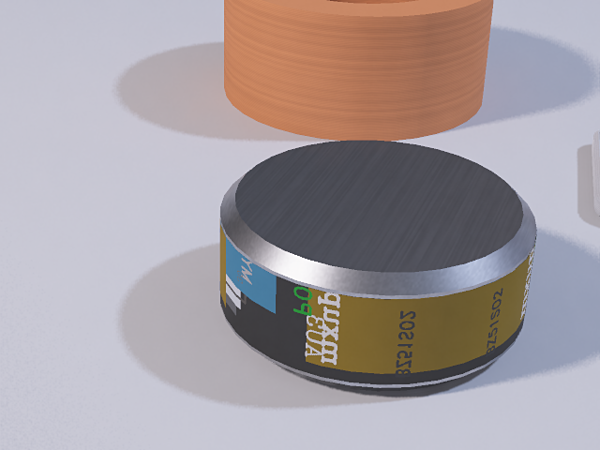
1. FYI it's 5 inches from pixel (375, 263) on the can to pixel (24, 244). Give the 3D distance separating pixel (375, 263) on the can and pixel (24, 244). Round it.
5 inches
